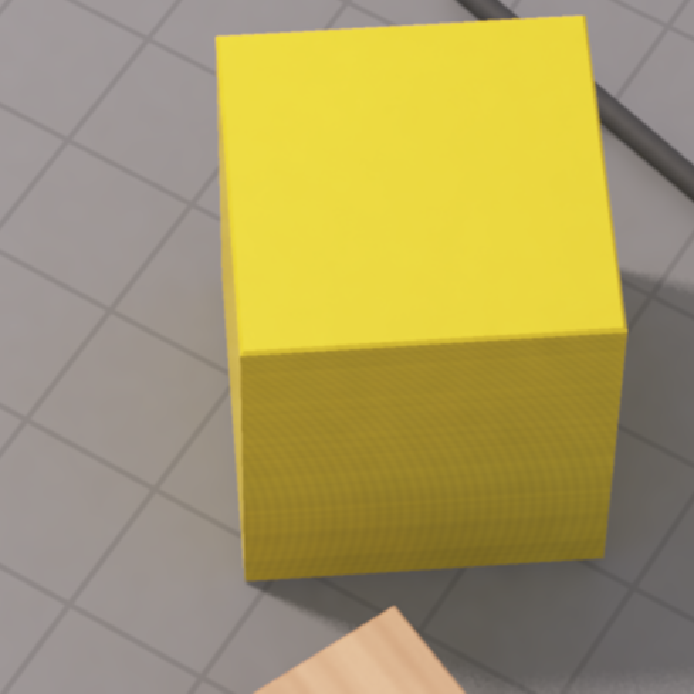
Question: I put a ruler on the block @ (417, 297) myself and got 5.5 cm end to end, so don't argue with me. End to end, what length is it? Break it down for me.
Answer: True size = 5.5 cm (as stated)
No estimate is needed, so the answer is 5.5 cm.
